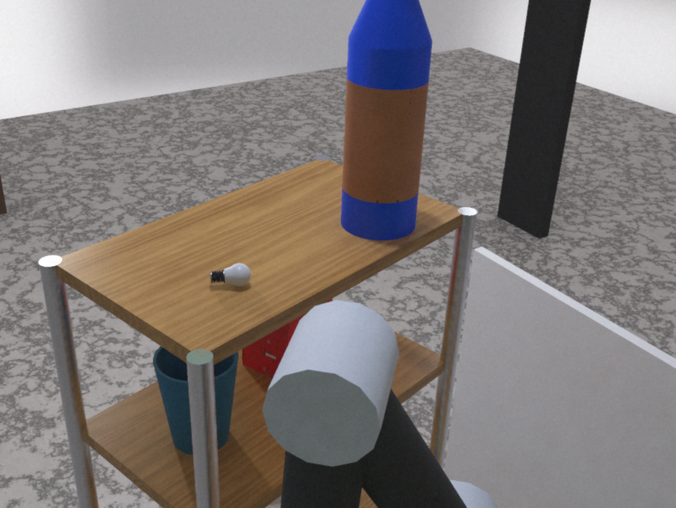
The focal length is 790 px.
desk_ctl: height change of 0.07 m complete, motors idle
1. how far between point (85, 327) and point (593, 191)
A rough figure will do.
Close to 2.69 m.
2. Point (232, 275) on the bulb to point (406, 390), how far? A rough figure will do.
Straight line: 0.29 m.
